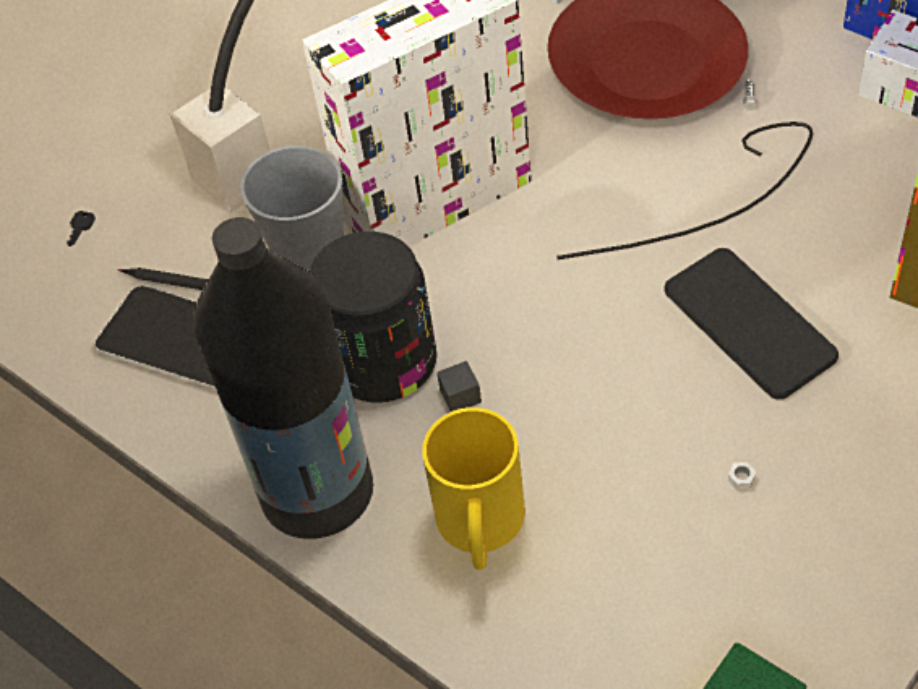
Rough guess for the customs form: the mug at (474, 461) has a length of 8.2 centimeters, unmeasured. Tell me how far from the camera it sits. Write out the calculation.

Physical size ~ 11.1 cm
Edges: (462, 408), (490, 550)
Size in pixels = sqrt((490 - 462)**2 + (550 - 408)**2) = 145 px
Focal length ~ 1540 px
Depth = focal length * physical size / size in pixels = 1540 * 11.1 / 145 = 117.9 cm
